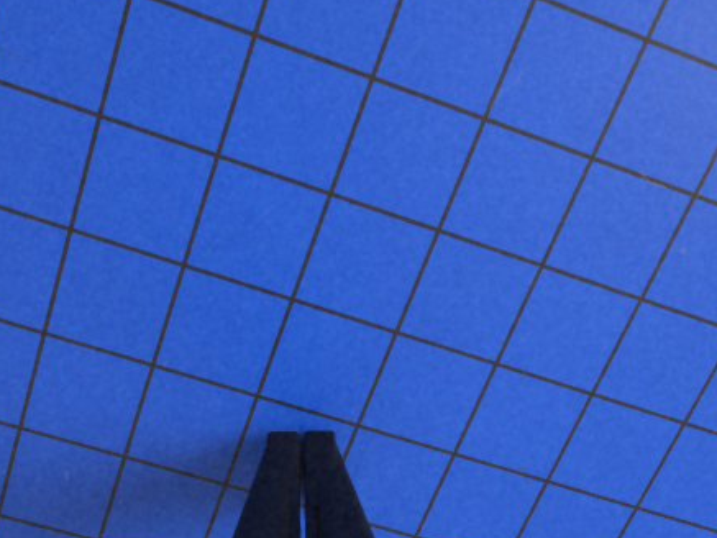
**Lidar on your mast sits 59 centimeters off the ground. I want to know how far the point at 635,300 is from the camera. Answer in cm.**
15

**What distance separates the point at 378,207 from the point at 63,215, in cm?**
6

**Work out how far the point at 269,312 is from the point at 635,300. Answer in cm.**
7

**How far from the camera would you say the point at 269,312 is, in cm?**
14

